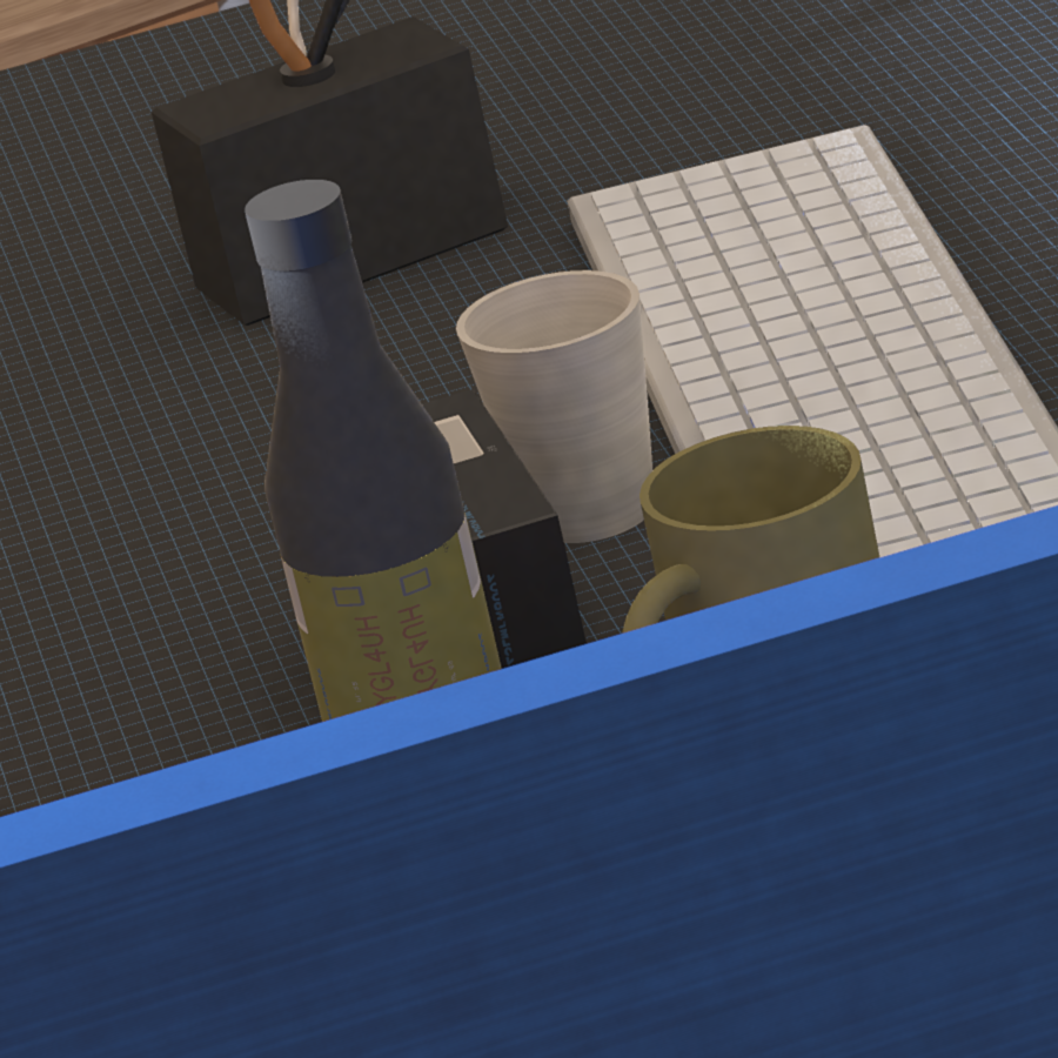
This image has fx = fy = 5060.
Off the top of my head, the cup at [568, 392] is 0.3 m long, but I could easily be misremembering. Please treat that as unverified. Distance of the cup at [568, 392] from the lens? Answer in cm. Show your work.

Physical span ≈ 9.9 cm
Edge pixels: (535, 277), (628, 529)
Span in pixels = √((628 − 535)² + (529 − 277)²) = 269 px
Distance from the camera = focal length × physical span ÷ span in pixels = 5060 × 9.9 ÷ 269 = 186.2 cm
